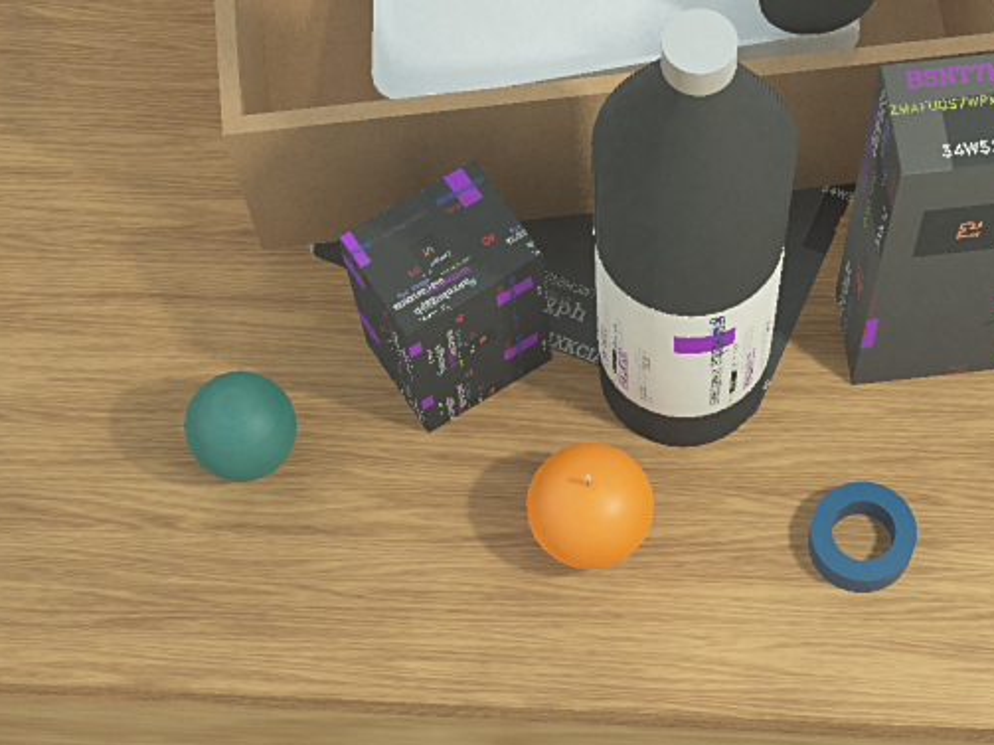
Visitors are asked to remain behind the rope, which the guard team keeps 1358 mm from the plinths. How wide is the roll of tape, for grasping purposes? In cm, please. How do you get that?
Depth: about 106.4 cm
Edges: (809, 537), (915, 537)
Size in pixels = 915 - 809 = 106 px
Focal length: about 2120 px
Physical size = depth * size in pixels / focal length = 106.4 * 106 / 2120 = 5.3 cm
